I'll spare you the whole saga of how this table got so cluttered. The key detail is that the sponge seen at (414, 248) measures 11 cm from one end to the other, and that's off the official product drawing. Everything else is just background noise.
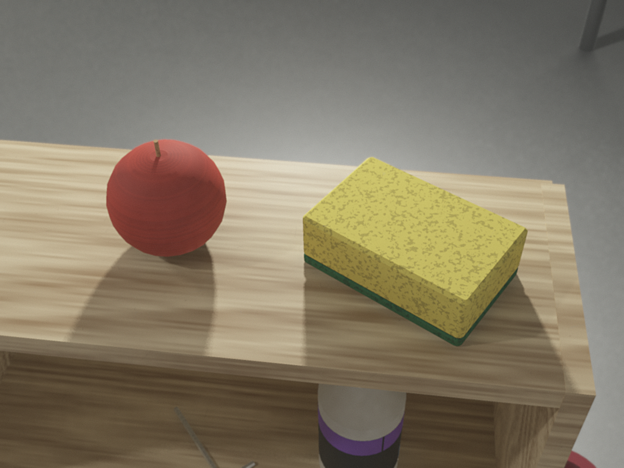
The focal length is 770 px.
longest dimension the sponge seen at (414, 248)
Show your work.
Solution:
Actual size = 11.0 cm (as stated)
So the length is 11.0 cm.
